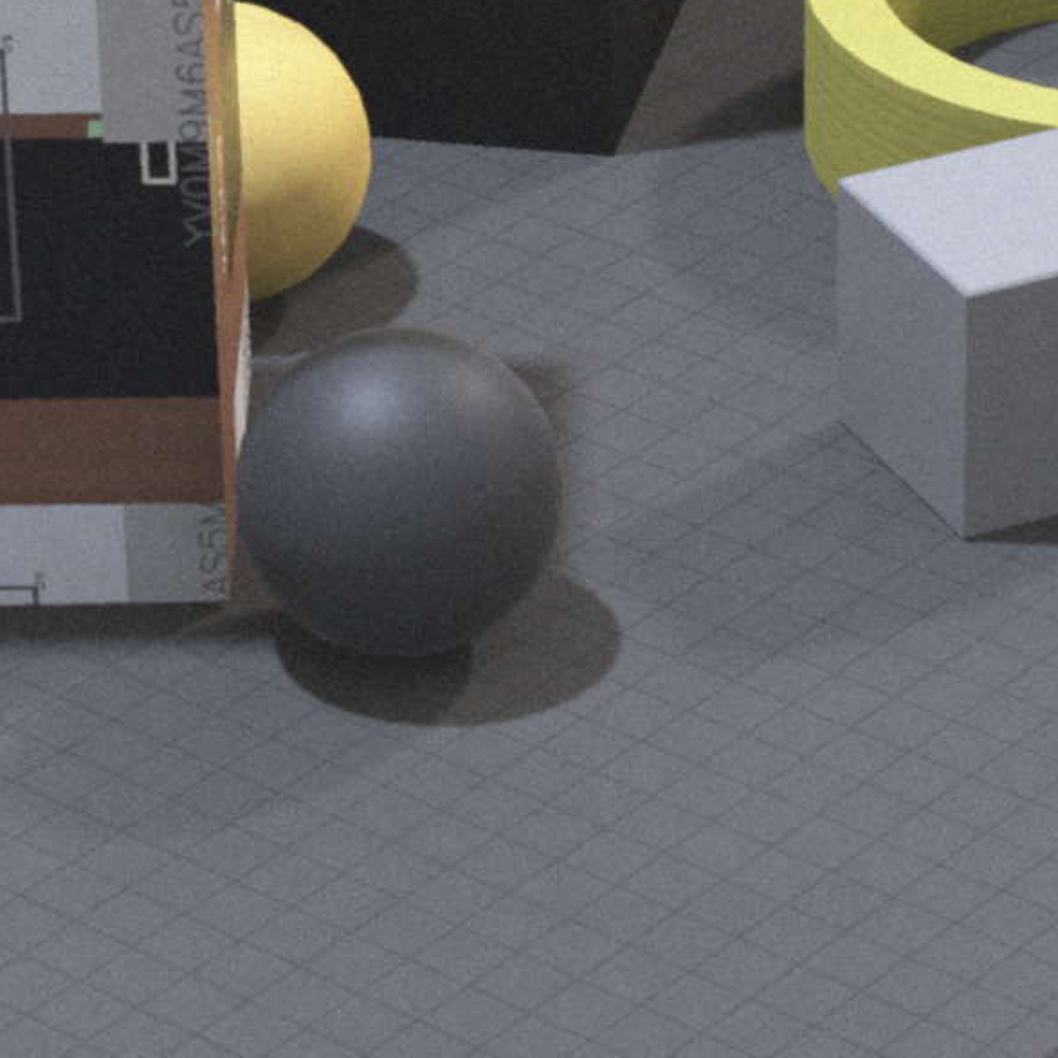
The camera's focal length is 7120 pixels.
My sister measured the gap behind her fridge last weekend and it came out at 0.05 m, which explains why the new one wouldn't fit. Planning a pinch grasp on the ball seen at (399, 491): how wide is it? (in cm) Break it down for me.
Distance ≈ 85.0 cm
Endpoints: (235, 492), (561, 492)
Apparent size = 561 - 235 = 326 px
Actual size = distance * apparent size / focal length = 85.0 * 326 / 7120 = 3.9 cm
